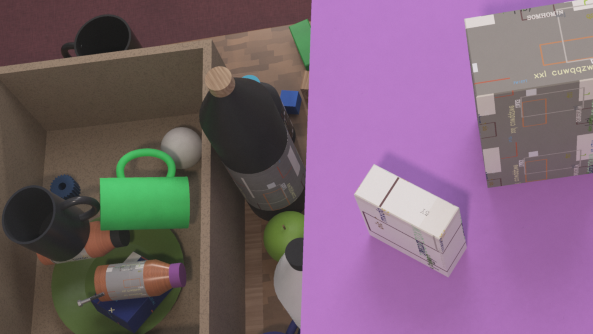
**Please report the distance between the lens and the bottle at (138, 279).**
139 cm

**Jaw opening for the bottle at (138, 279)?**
4 cm

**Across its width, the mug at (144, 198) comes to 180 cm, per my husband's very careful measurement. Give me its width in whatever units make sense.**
Roughly 11 cm. The 180 cm figure must have the wrong number or unit.

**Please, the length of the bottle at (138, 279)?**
11 cm

